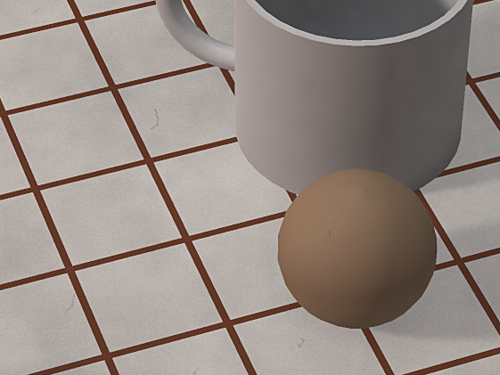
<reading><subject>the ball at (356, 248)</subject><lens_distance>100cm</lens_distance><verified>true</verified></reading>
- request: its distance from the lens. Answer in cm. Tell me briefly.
100cm from the camera.
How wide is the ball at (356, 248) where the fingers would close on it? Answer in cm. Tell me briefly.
7.3cm
